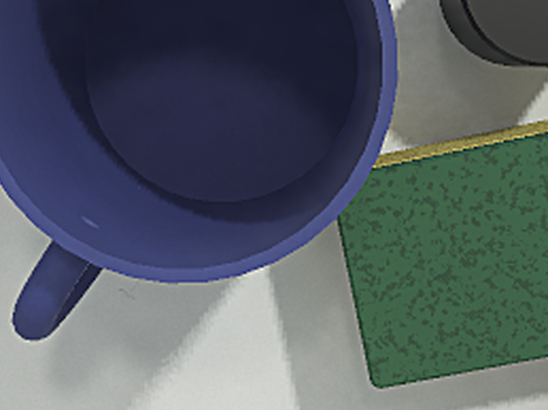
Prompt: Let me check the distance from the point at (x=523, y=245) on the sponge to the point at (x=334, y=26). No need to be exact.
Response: I get 0.09 meters.

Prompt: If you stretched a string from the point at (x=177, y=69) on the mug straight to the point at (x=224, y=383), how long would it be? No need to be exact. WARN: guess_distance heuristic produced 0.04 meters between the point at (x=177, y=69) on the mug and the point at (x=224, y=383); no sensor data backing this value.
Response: About 0.1 meters apart.

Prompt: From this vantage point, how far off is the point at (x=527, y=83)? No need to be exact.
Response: Its depth is about 0.33 meters.

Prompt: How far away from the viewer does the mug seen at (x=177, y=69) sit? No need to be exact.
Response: Approximately 0.33 meters.

